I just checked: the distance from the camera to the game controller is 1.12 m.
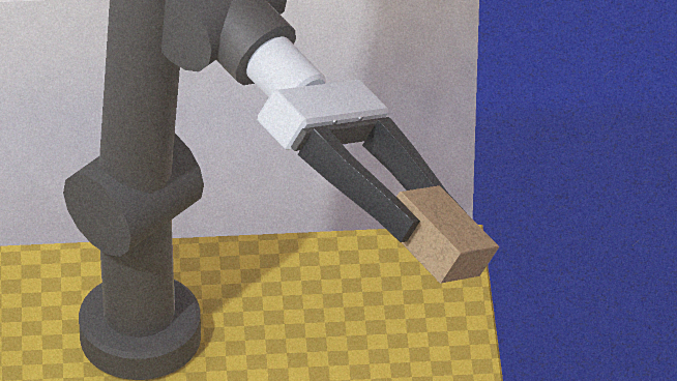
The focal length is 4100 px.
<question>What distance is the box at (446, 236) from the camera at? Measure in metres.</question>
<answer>3.25 m</answer>
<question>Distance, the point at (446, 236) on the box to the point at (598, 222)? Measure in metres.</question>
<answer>1.66 m</answer>
